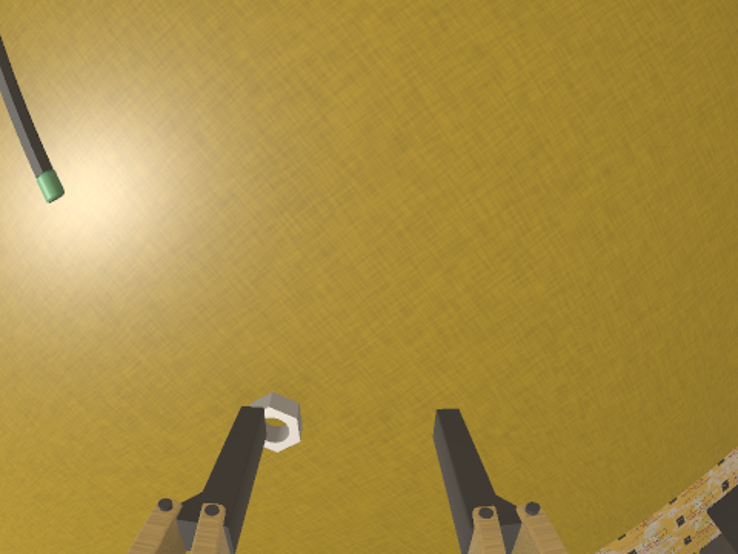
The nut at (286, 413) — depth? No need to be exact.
Maybe 21 cm.
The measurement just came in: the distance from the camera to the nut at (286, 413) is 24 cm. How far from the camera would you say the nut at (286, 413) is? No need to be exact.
24 cm, going by the figure you gave.
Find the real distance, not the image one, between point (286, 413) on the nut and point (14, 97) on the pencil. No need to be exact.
It comes to 23 cm.
